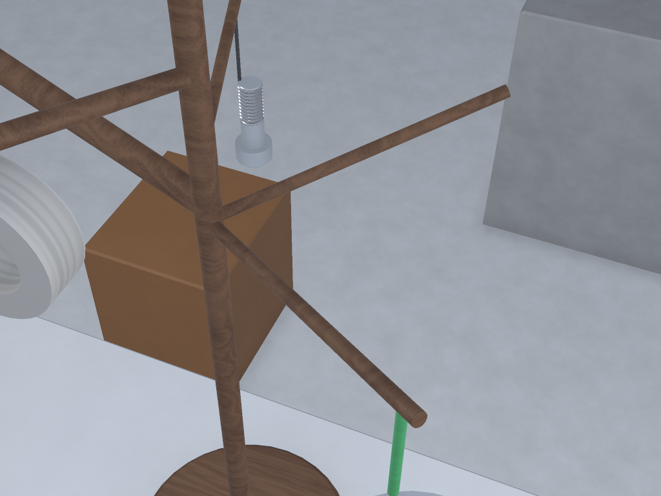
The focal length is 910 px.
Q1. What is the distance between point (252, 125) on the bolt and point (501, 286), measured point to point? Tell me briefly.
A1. 1530 mm

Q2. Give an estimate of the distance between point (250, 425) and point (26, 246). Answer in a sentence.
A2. They're about 382 mm apart.

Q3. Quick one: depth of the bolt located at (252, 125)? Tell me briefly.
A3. Roughly 445 mm.

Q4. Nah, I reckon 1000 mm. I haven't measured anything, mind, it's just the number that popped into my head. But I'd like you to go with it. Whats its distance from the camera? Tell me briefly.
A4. Depth: 445 mm.

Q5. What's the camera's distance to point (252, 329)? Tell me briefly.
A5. Maybe 1714 mm.

